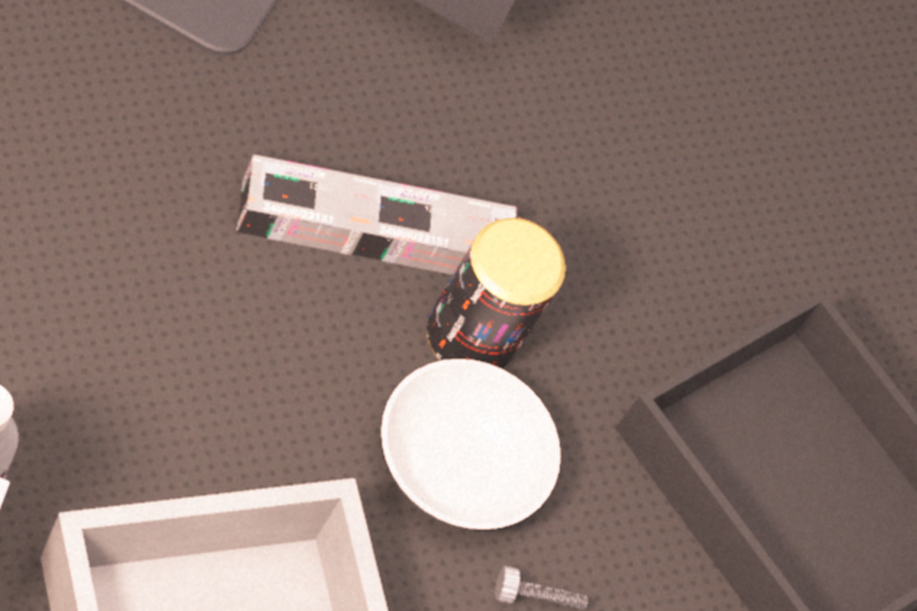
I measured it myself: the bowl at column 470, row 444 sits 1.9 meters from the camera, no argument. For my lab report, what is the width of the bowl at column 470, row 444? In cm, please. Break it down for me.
Depth = 190.0 cm (your figure)
Edge pixels: (383, 444), (557, 444)
Apparent size = 557 - 383 = 174 px
Focal length ≈ 2960 px
True size = depth · apparent size / focal length = 190.0 · 174 / 2960 = 11.2 cm
